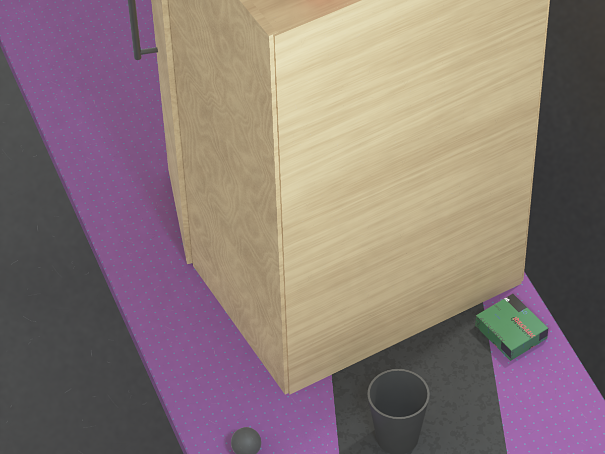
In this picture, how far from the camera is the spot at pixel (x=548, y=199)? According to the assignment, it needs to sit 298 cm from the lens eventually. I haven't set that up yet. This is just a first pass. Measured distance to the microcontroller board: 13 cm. 376 cm
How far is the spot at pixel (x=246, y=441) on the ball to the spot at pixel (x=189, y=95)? 49 cm
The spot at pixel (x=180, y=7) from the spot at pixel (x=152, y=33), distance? 79 cm
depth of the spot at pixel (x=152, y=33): 350 cm
